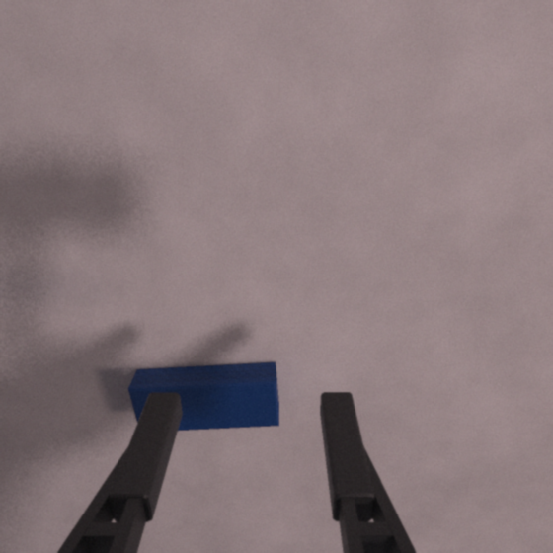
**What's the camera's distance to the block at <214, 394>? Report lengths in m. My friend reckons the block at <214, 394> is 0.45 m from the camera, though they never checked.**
0.234 m from the camera.

